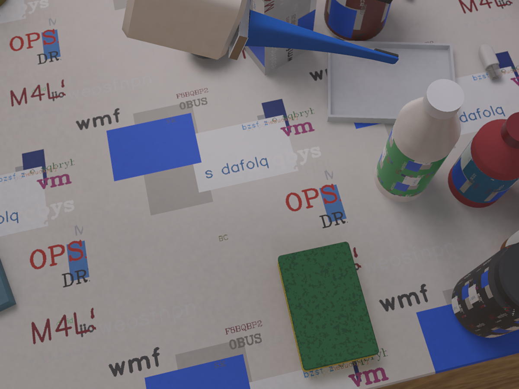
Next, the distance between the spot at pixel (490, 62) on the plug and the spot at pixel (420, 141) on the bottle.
230 millimetres

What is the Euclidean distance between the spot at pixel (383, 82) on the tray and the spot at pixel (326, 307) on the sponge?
273 millimetres

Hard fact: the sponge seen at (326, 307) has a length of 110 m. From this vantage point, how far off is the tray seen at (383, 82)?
670 millimetres

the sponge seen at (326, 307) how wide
73 millimetres

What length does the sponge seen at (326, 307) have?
About 111 millimetres, going by the photo. Is 110 m a typo?

